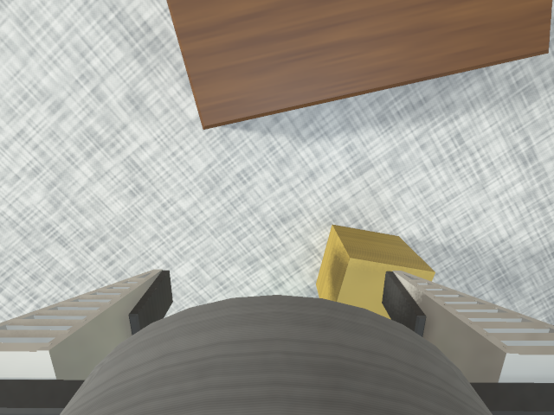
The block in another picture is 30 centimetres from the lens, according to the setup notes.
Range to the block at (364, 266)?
11.9 centimetres
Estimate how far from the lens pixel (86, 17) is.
12.1 centimetres
